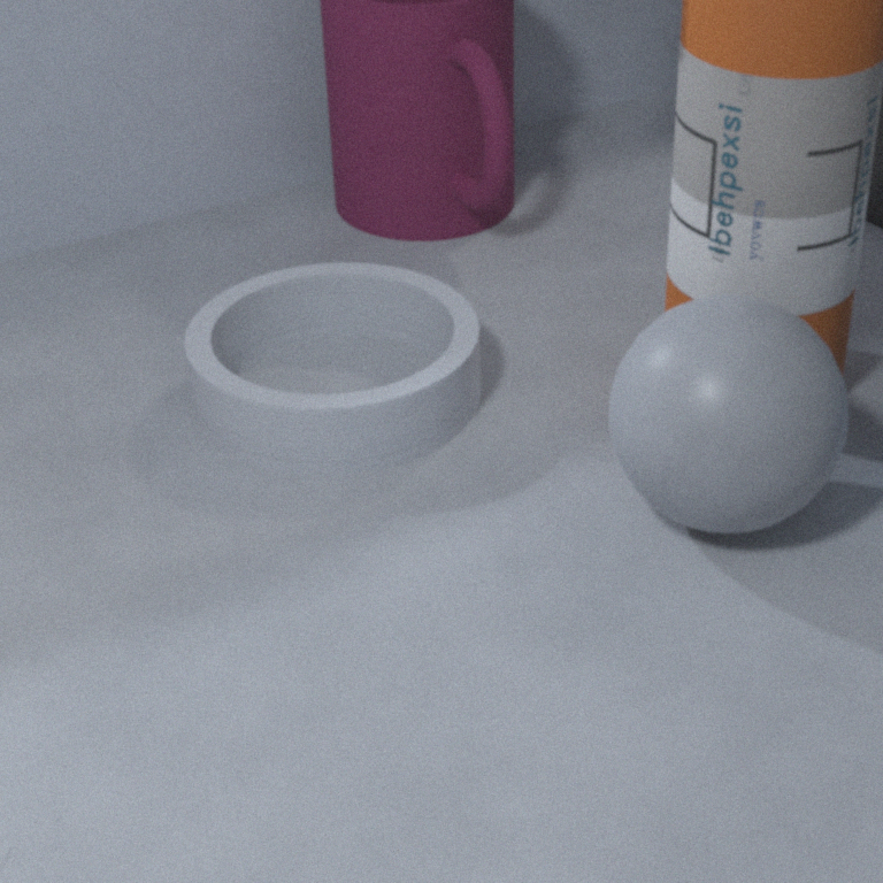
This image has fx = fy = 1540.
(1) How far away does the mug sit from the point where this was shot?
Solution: 22.1 inches
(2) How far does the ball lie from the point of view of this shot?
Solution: 15.7 inches
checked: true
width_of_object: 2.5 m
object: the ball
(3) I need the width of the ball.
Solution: I think there's been a mix-up: it looks like 2.5 inches, not 2.5 m.
